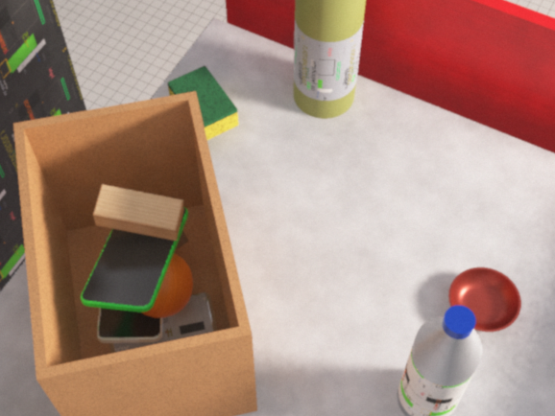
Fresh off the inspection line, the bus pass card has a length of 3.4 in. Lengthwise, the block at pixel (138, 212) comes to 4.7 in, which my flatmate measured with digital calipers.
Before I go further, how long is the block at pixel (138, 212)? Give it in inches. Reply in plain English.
4.7 in.
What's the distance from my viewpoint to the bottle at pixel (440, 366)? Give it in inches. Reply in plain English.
43.3 in.
